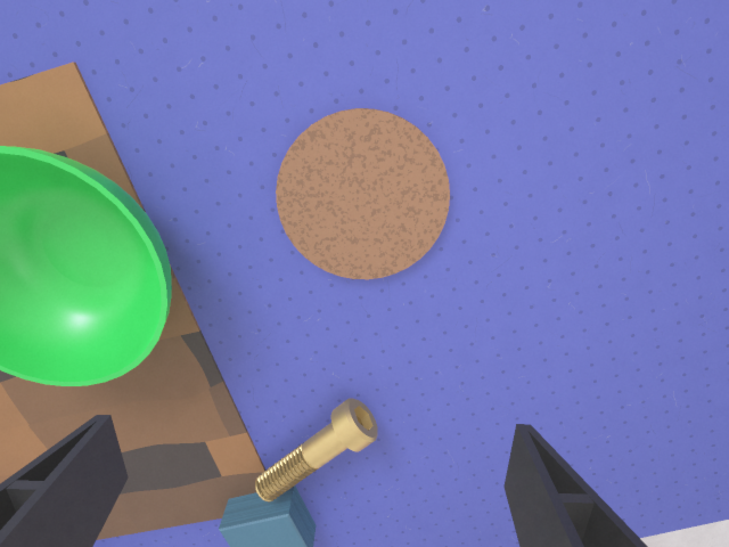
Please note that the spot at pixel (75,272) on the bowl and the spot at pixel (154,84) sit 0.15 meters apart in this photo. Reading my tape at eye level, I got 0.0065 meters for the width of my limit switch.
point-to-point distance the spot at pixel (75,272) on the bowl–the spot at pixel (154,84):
0.15 meters.
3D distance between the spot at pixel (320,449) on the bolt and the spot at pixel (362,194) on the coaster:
0.21 meters.
